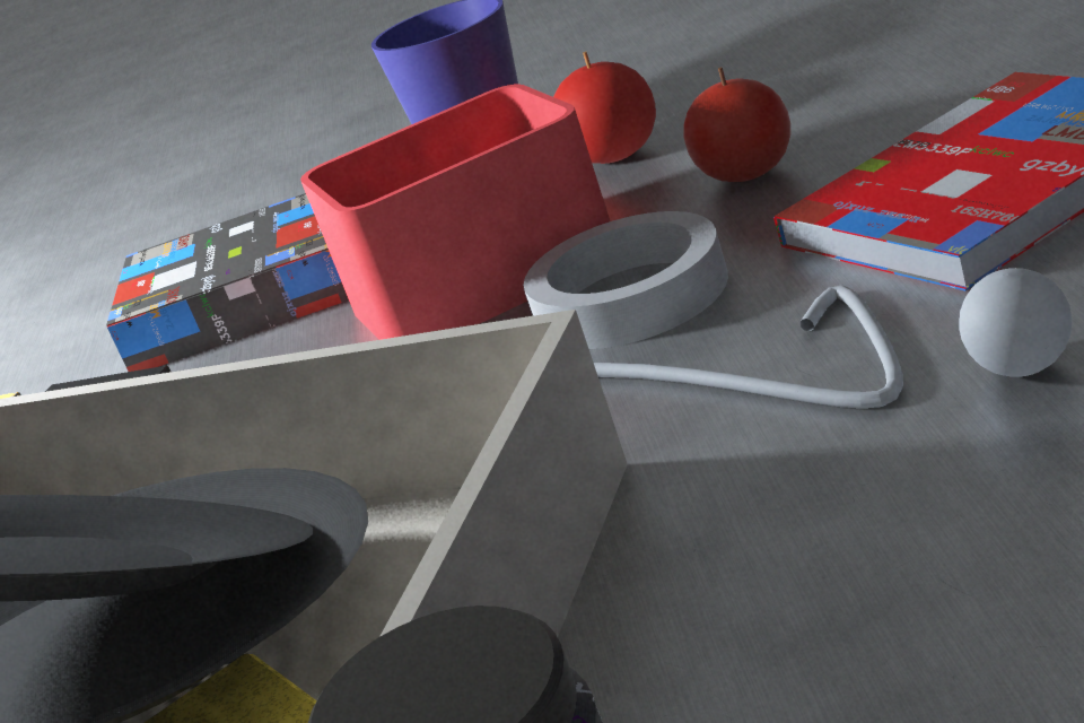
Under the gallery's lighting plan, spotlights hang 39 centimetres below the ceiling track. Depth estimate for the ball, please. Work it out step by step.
Actual size ≈ 4.2 cm
Endpoints: (965, 347), (1065, 297)
Apparent size = sqrt((1065 - 965)^2 + (347 - 297)^2) = 112 px
Focal length ≈ 1590 px
Distance = focal length * actual size / apparent size = 1590 * 4.2 / 112 = 59.6 cm
